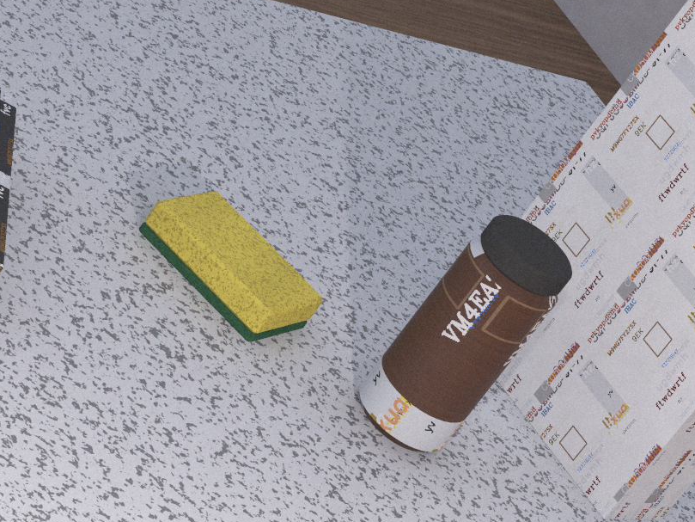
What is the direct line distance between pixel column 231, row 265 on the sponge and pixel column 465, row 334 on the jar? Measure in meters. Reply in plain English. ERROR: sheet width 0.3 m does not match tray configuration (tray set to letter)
Estimated: 0.15 m.
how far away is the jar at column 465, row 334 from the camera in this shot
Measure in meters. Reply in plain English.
Estimated at 1.72 m.
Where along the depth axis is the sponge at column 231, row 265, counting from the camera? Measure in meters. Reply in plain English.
Its depth is about 1.76 m.
